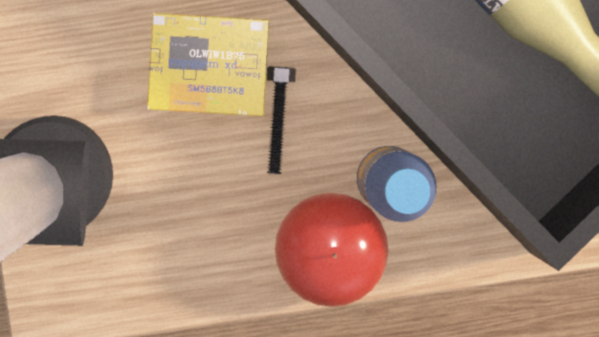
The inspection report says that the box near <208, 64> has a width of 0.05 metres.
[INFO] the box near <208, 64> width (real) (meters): 0.05
